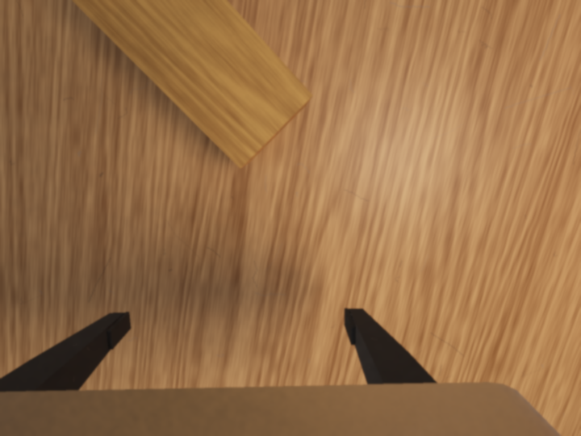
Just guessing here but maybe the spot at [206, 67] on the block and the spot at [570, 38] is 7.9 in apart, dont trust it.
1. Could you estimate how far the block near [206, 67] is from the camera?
5.5 in
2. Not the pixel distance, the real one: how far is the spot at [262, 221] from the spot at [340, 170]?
2.1 in
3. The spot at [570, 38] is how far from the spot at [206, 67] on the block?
7.5 in
